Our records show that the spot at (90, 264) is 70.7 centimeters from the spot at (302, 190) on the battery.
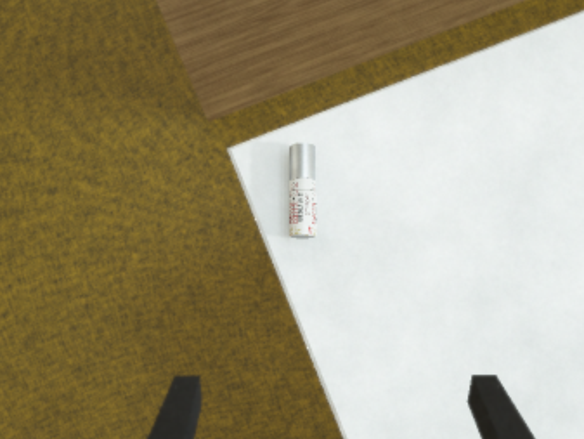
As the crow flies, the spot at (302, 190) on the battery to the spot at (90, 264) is 70.7 centimeters.
